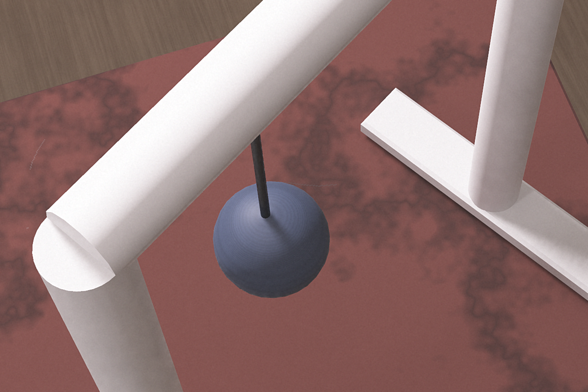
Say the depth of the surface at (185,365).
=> Relative to the camera, the surface at (185,365) sits at a depth of 0.761 meters.
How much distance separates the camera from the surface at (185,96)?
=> The distance from the camera to the surface at (185,96) is 0.418 meters.
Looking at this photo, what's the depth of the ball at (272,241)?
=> Seen from the camera, the ball at (272,241) lies at a depth of 0.517 meters.
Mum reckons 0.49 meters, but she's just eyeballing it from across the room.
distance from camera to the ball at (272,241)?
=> The ball at (272,241) is at a depth of 0.517 meters.
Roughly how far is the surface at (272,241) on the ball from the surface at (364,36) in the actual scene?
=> Between the surface at (272,241) on the ball and the surface at (364,36), the distance is 0.346 meters.
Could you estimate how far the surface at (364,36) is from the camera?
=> The distance between the lens and the surface at (364,36) is 0.843 meters.
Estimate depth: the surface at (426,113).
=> Relative to the camera, the surface at (426,113) sits at a depth of 0.803 meters.
